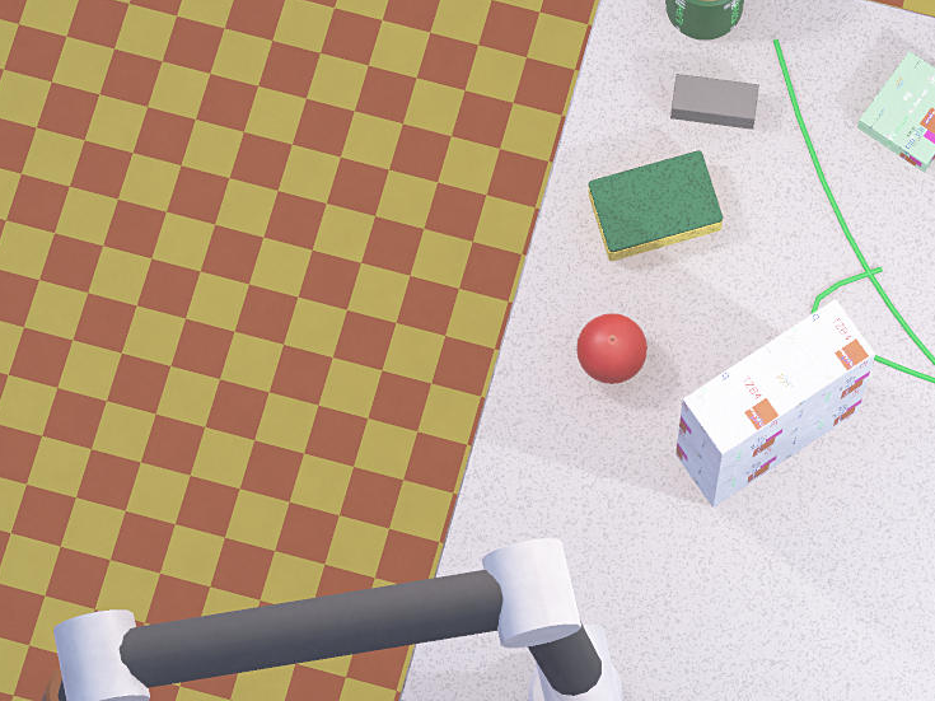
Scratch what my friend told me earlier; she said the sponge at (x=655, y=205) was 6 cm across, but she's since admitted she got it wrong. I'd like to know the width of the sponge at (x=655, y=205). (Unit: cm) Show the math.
Depth ≈ 378.1 cm
Edge pixels: (644, 165), (666, 245)
Size in pixels = √((666 - 644)² + (245 - 165)²) = 83 px
Focal length ≈ 4010 px
Physical size = depth × size in pixels / focal length = 378.1 × 83 / 4010 = 7.8 cm
